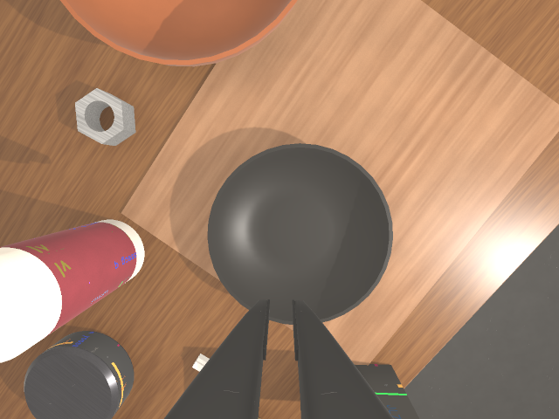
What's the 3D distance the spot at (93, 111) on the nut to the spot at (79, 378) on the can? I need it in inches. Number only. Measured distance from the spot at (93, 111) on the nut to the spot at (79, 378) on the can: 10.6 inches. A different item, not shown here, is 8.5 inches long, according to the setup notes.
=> 10.6
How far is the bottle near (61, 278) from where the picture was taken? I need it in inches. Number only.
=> 8.6
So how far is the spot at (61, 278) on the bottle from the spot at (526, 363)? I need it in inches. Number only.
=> 66.9
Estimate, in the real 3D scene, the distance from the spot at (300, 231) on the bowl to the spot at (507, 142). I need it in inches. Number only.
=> 8.8
